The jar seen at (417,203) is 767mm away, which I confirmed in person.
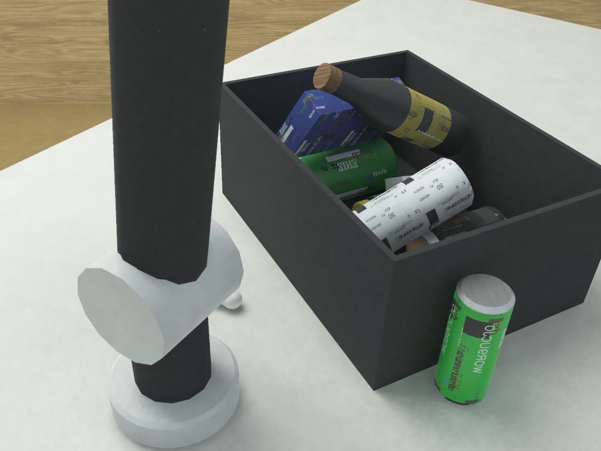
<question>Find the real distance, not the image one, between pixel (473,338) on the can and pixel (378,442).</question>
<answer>approx. 141mm</answer>
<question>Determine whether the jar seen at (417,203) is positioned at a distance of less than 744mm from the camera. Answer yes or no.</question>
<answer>no</answer>
